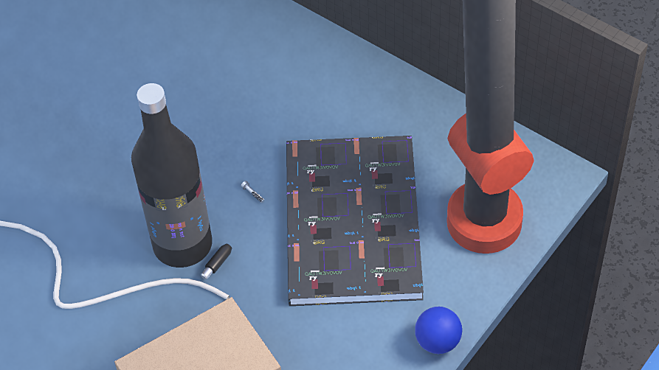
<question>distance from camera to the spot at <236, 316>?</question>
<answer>Roughly 1.74 m from the viewpoint.</answer>
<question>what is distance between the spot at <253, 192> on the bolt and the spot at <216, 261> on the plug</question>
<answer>I'd say 0.12 m.</answer>
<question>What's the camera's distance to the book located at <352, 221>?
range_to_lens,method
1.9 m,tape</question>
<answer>The stated value is 1.9 m.</answer>
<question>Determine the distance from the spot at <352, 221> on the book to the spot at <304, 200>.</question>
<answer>0.07 m</answer>
